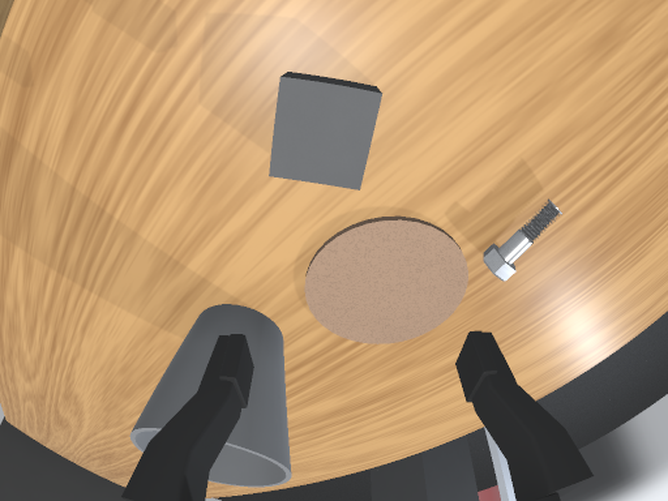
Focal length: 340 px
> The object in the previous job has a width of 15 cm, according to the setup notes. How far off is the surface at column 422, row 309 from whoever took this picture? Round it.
20 cm
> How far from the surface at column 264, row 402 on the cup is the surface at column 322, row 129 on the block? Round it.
13 cm
